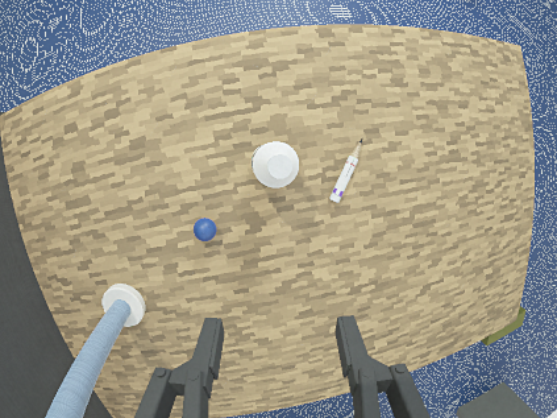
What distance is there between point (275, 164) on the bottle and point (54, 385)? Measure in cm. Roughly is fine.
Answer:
64
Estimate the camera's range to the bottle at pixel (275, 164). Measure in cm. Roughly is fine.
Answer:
35
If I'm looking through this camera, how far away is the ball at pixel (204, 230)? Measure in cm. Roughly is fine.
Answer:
46
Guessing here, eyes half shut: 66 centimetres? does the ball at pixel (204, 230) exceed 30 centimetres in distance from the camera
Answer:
yes
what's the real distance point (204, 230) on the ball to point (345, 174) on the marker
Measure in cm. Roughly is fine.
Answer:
25
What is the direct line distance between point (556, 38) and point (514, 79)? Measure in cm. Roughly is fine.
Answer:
188
